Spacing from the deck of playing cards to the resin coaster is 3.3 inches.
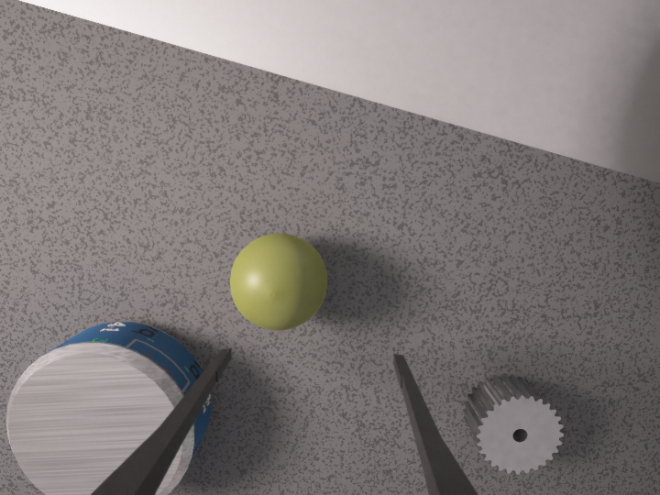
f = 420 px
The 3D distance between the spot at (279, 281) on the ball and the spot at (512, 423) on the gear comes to 5.1 inches.
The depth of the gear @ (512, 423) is 7.7 inches.
